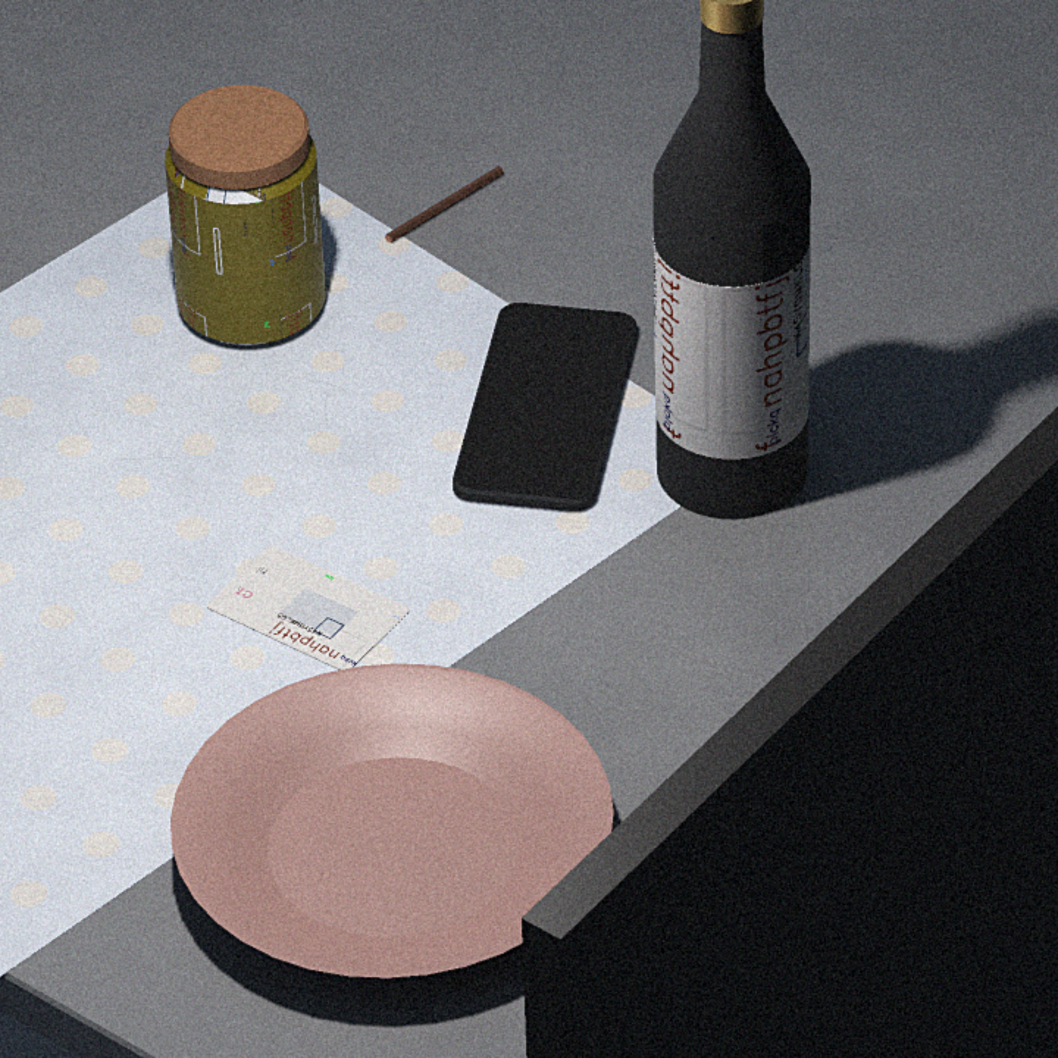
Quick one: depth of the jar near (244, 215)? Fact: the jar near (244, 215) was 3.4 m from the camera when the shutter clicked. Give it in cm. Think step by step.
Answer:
Depth ~ 340.0 cm (given)
No estimate is needed, so the answer is 340.0 cm.
